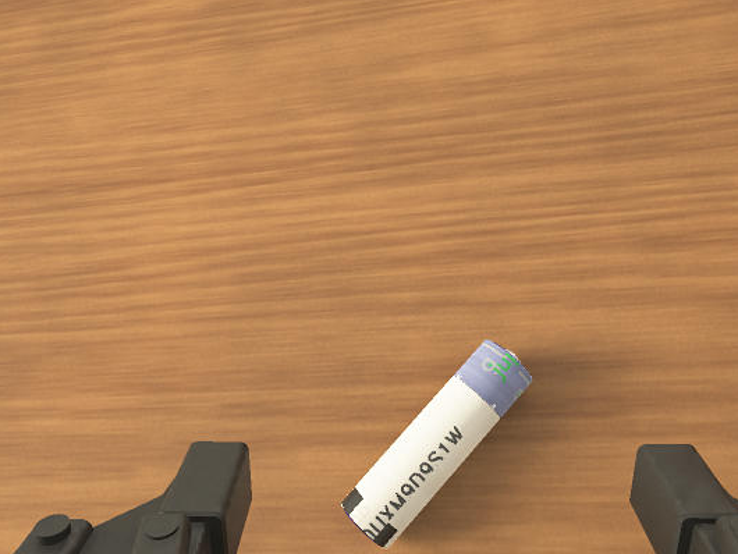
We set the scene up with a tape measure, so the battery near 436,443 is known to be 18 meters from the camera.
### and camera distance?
It looks closer to 0.149 meters, so I'd double-check that 18 meters.

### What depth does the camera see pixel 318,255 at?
Roughly 0.19 meters.

